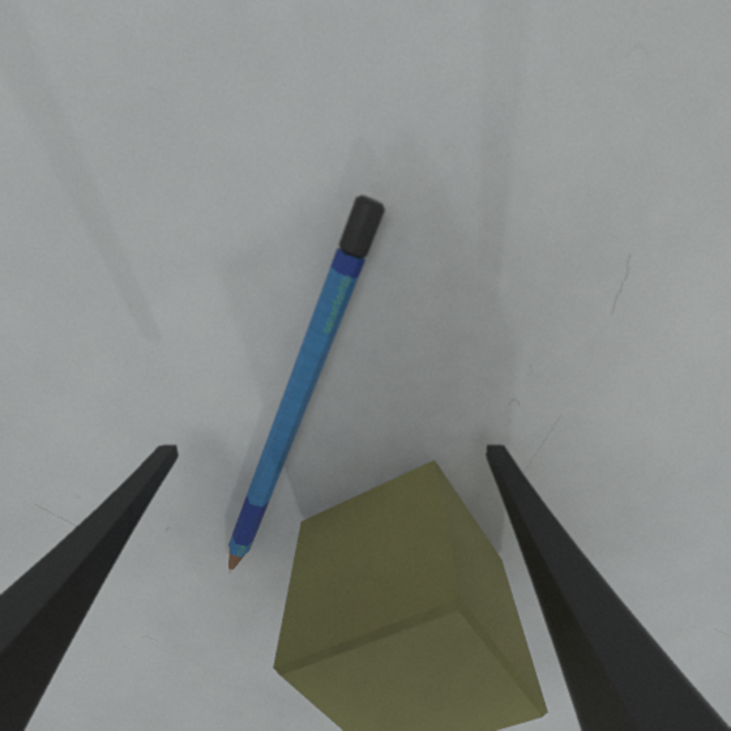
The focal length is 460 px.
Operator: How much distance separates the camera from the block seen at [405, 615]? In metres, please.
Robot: Approx. 0.102 meters
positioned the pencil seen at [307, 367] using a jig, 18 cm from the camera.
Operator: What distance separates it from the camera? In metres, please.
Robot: 0.18 meters
